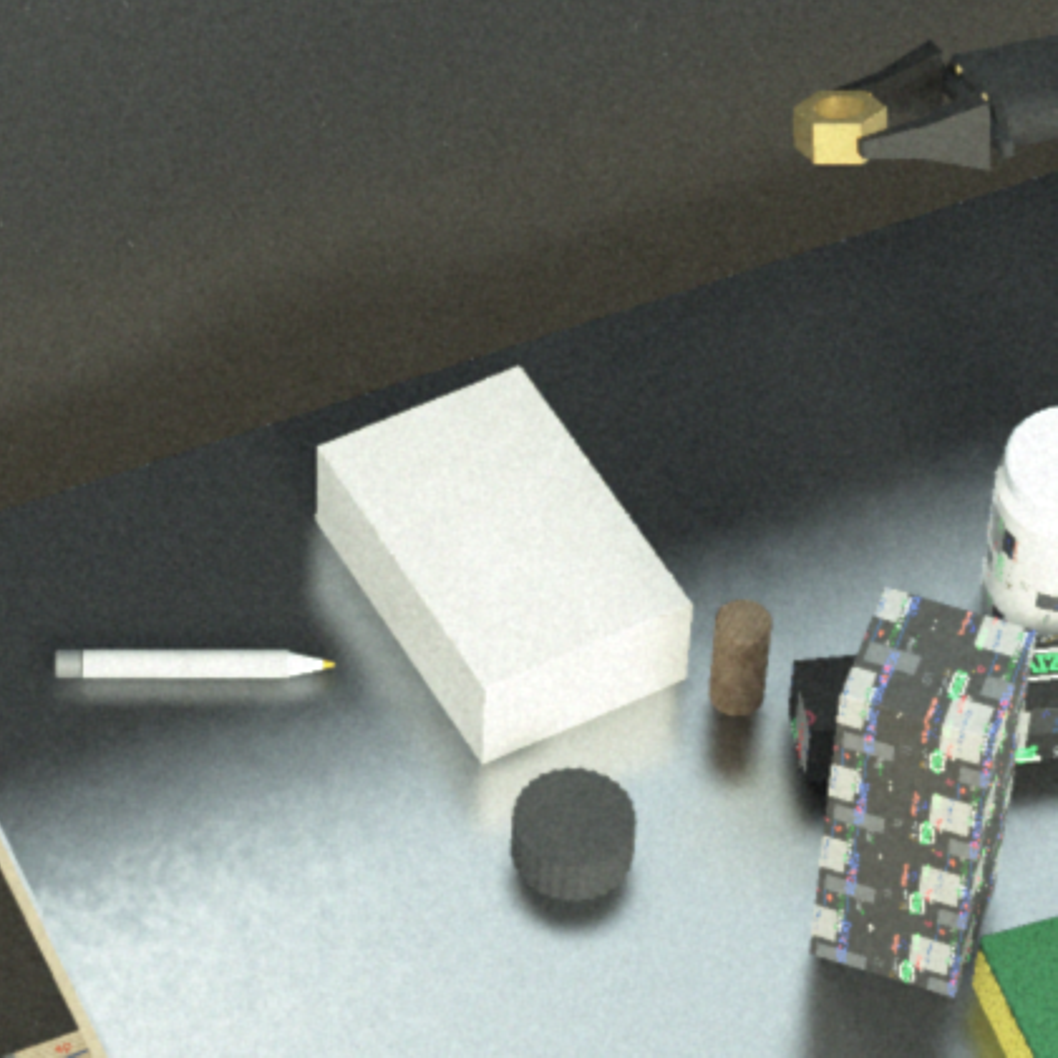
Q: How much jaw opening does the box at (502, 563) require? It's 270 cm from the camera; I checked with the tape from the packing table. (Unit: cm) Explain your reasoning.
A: Distance = 270.0 cm (given)
Edge pixels: (396, 634), (608, 489)
Size in pixels = sqrt((608 - 396)^2 + (634 - 489)^2) = 257 px
Focal length: about 6170 px
Real size = distance * size in pixels / focal length = 270.0 * 257 / 6170 = 11.2 cm
